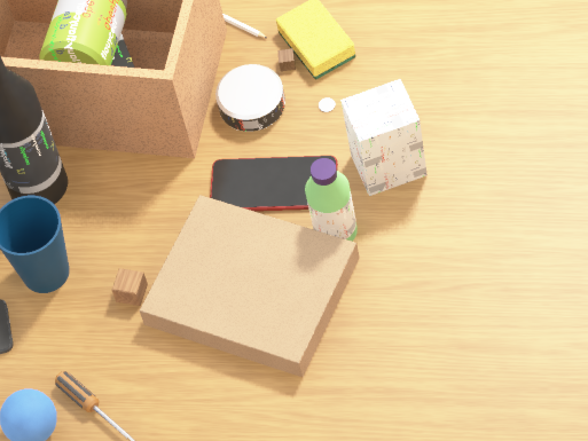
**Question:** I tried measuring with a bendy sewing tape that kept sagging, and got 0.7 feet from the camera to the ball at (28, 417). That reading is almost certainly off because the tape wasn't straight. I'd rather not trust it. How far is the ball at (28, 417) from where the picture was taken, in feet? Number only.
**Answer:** 8.5

